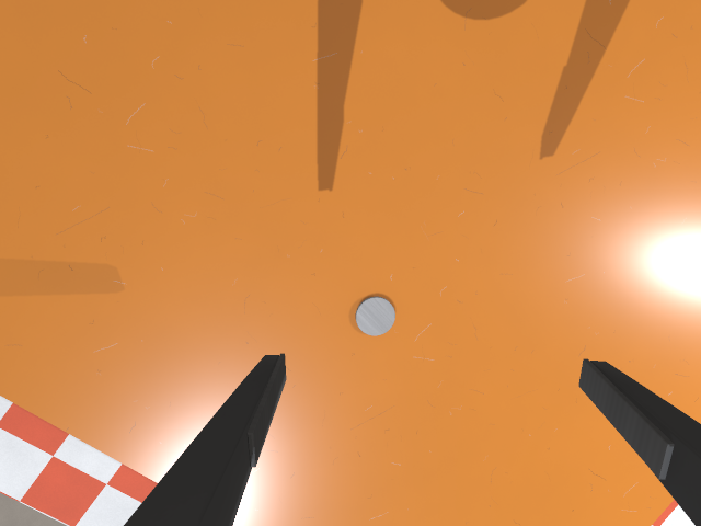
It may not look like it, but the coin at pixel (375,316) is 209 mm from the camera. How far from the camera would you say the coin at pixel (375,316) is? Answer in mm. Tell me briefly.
Using the given value, 209 mm.
